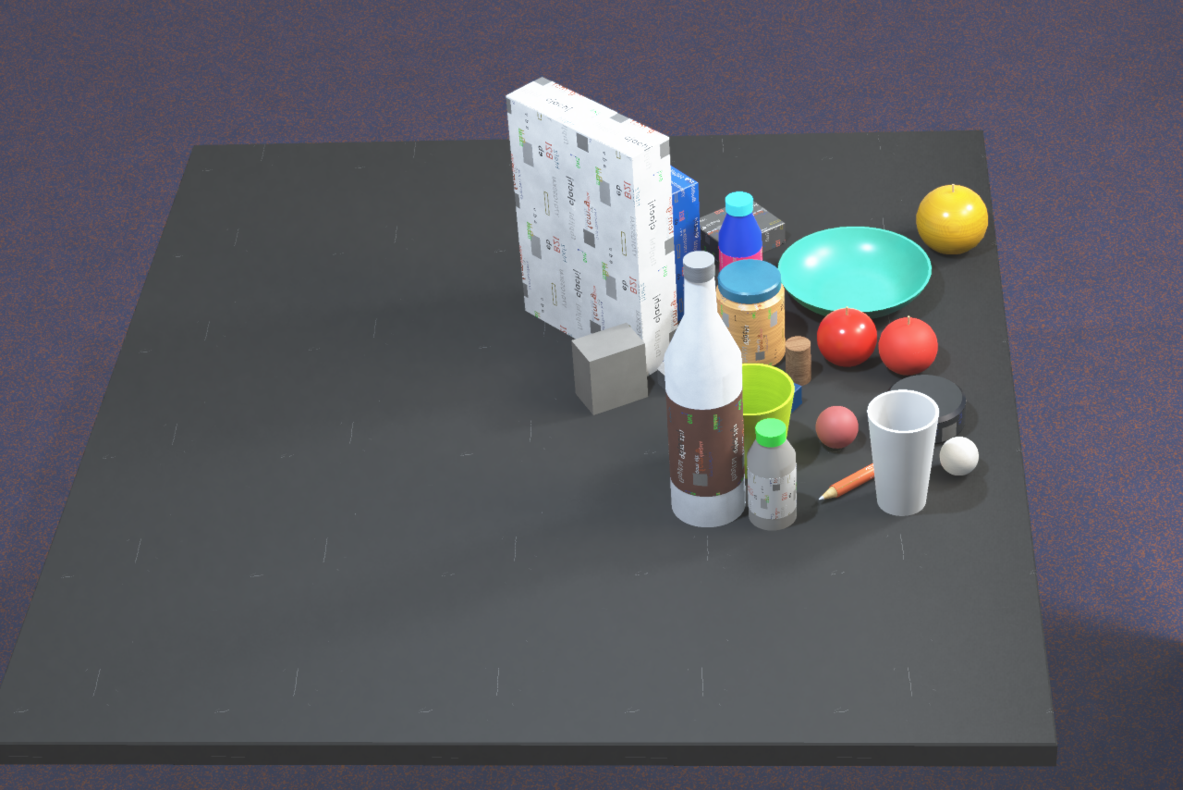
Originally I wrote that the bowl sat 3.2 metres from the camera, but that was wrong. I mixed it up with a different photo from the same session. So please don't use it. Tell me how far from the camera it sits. around 2.91 metres
